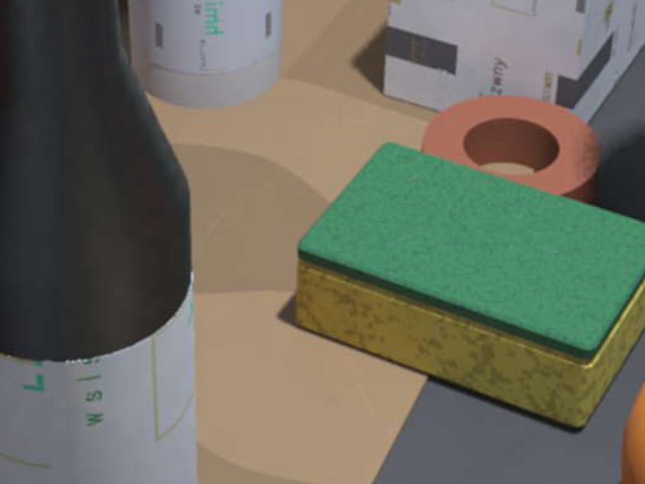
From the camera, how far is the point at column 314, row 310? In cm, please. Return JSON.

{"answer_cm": 62.1}

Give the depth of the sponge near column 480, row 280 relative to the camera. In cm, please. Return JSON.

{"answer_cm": 59.8}

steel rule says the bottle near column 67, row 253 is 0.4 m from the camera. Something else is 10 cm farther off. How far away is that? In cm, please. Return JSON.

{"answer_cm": 50}

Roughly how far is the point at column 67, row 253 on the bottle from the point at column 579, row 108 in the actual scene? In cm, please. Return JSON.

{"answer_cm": 29}

